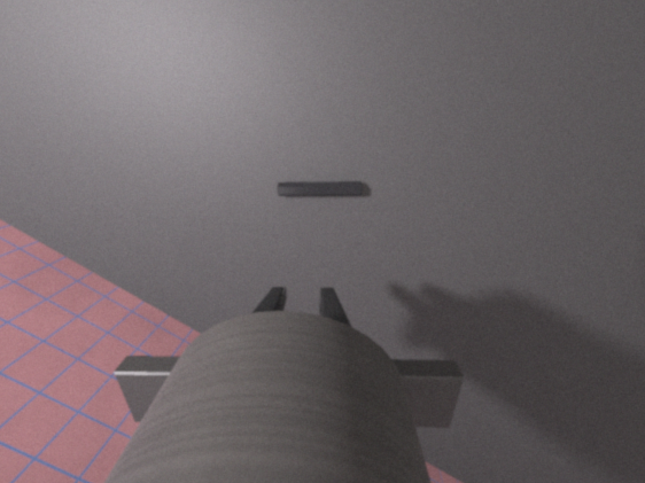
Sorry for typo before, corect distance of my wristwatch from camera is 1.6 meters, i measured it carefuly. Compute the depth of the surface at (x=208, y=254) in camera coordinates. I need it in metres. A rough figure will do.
approx. 0.2 meters
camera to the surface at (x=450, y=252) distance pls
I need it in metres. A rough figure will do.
approx. 0.18 meters
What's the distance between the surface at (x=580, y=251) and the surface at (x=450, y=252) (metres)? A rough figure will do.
approx. 0.08 meters
